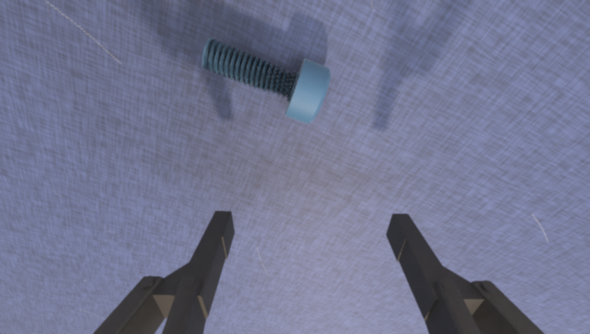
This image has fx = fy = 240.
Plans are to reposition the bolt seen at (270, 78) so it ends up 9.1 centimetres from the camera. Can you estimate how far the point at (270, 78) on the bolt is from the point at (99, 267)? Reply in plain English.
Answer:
The segment joining the point at (270, 78) on the bolt and the point at (99, 267) has a length of 27 centimetres.
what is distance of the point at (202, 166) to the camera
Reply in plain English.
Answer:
The depth at the point at (202, 166) is 17.3 centimetres.
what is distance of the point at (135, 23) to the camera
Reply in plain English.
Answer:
The point at (135, 23) is at a depth of 12.6 centimetres.
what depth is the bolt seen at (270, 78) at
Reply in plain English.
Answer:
The distance from the camera to the bolt seen at (270, 78) is 11.9 centimetres.
